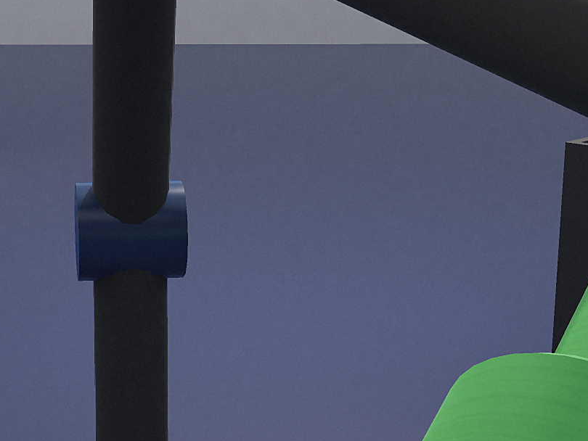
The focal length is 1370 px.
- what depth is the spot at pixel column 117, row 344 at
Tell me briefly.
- 752 millimetres from the camera.
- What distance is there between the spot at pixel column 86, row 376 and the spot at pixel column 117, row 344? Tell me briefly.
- Just about 320 millimetres.
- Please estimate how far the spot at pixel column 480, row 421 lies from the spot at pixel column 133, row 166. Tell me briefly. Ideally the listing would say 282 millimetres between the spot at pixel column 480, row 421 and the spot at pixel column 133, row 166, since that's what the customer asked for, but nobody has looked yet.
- Straight line: 417 millimetres.
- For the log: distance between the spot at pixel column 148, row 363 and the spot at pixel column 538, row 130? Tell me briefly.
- I get 1616 millimetres.
